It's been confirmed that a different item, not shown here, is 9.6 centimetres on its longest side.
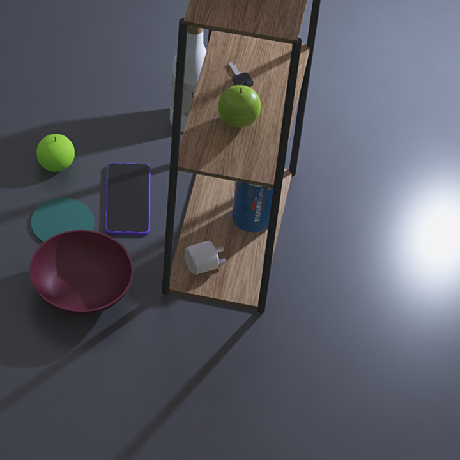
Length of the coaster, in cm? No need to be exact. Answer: 10 centimetres
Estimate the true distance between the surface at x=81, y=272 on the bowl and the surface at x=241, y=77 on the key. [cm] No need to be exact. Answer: 40 centimetres
